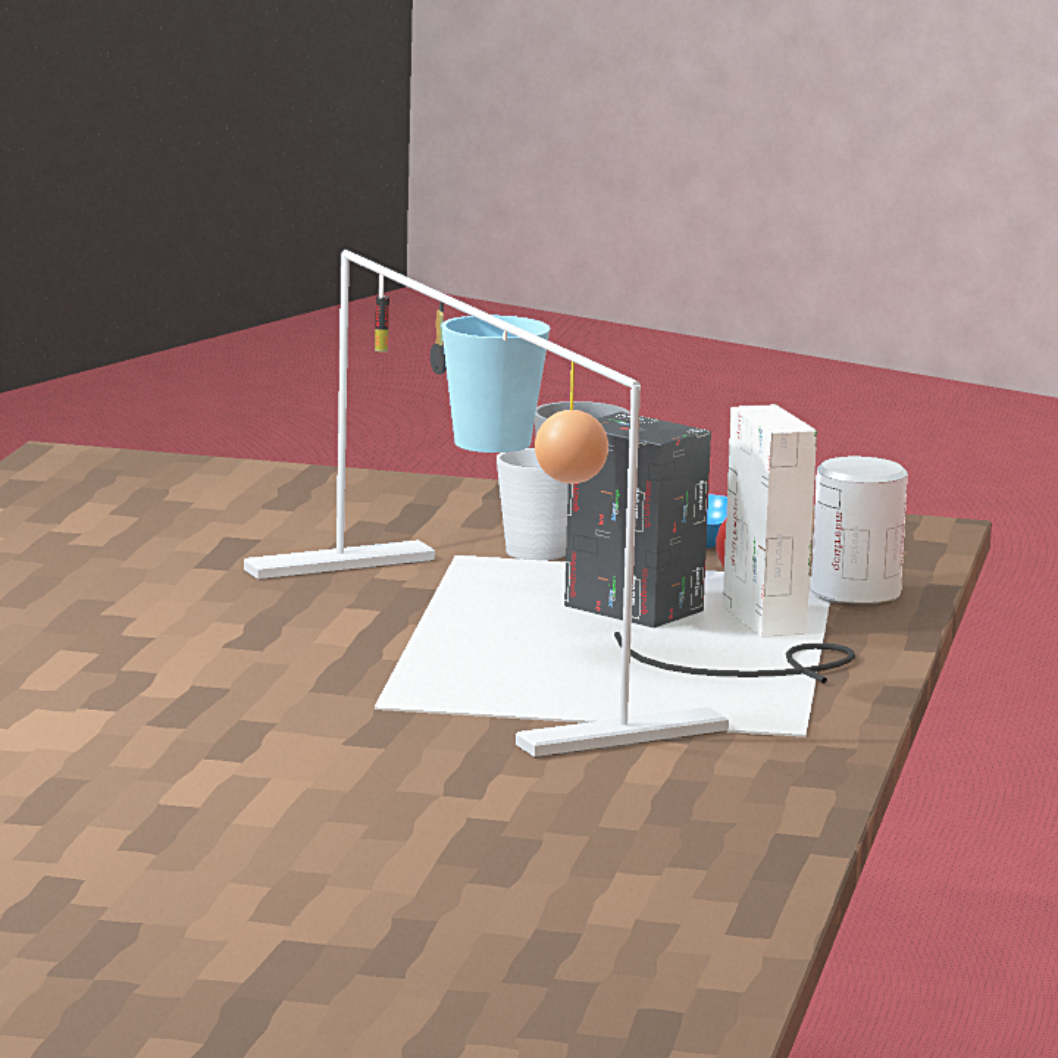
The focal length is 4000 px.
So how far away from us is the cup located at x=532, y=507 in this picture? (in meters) 3.35 meters
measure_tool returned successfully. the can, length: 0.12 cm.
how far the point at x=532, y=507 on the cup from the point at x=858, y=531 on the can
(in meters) 0.29 meters
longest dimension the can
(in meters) About 0.12 meters, going by the photo. Is 0.12 cm a typo?
